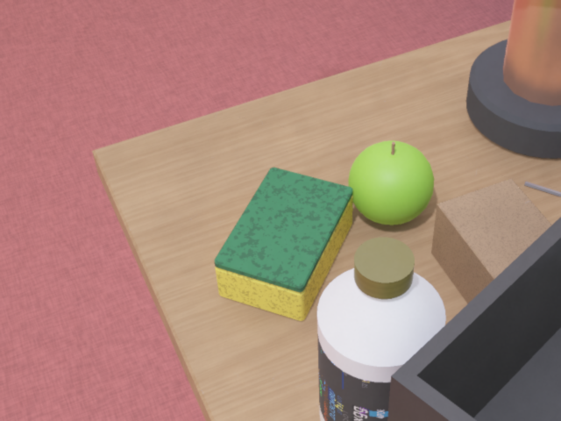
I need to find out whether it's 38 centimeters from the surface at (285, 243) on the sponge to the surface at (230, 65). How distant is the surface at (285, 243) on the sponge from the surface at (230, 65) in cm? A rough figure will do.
148 centimeters

